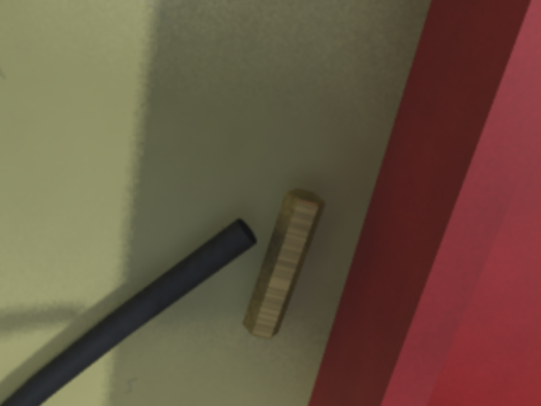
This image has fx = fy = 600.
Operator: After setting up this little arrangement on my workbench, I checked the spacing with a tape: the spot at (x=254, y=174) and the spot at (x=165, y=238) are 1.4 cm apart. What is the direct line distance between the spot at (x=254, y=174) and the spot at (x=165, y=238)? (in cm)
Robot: 1.4 cm
